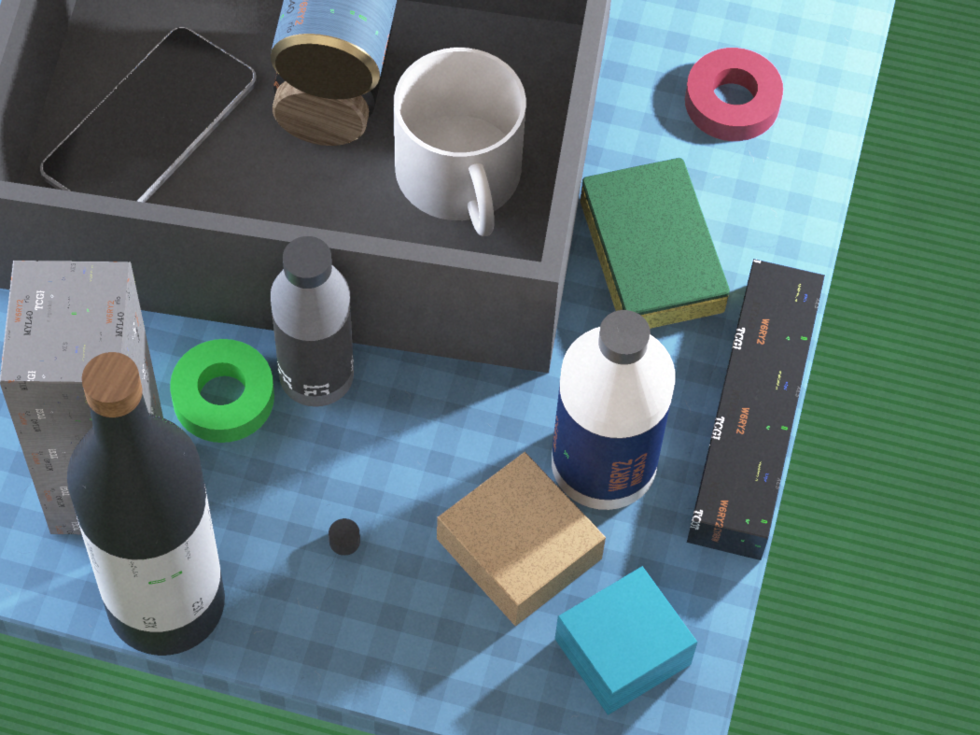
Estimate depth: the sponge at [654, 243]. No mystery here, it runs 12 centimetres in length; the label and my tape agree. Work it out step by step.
Actual span ≈ 12.0 cm, as given
Opposite edges: (629, 167), (679, 322)
Span in the image = √((679 - 629)² + (322 - 167)²) = 163 px
Focal length ≈ 2320 px
Distance = focal length × actual span / span in the image = 2320 × 12.0 / 163 = 170.8 cm
